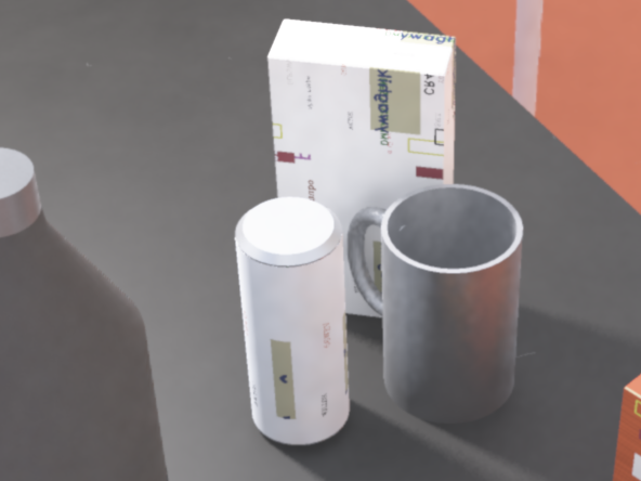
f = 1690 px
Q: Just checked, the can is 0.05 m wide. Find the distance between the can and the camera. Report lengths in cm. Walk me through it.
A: Real size = 5.0 cm, as given
Endpoints: (244, 326), (345, 316)
Size in the image = sqrt((345 - 244)^2 + (326 - 316)^2) = 101 px
Depth = focal length * real size / size in the image = 1690 * 5.0 / 101 = 83.7 cm
